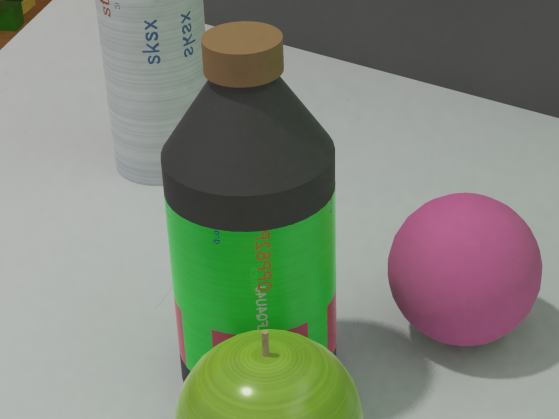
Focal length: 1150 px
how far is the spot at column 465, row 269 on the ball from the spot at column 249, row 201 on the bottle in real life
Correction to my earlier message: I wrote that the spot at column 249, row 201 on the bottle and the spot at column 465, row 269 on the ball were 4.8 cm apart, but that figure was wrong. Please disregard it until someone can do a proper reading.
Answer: 10.5 cm
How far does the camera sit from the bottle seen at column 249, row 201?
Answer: 41.9 cm
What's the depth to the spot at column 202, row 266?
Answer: 44 cm
